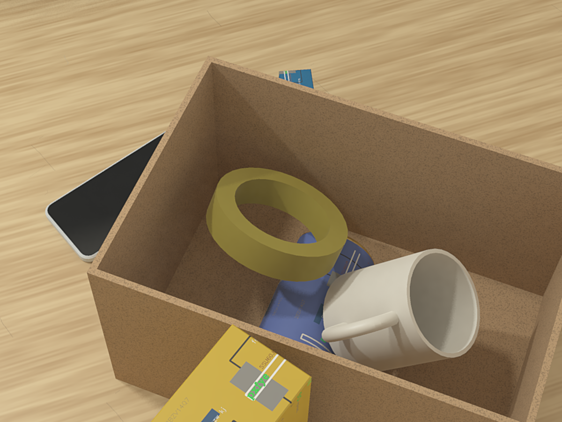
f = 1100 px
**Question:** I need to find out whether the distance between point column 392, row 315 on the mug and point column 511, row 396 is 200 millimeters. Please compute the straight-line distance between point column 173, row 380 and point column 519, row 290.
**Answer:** Straight line: 297 millimeters.

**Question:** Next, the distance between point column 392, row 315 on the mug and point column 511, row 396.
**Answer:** Straight line: 162 millimeters.

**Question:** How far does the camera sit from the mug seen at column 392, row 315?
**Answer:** Estimated at 759 millimeters.

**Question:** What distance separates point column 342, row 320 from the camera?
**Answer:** It's roughly 803 millimeters from the lens.

